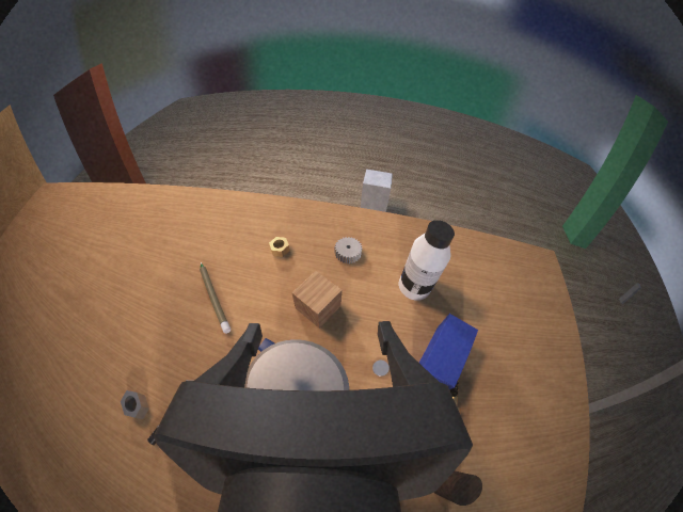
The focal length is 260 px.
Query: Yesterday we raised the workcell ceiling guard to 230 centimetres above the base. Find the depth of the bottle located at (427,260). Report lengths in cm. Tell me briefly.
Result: 26.4 centimetres or so.
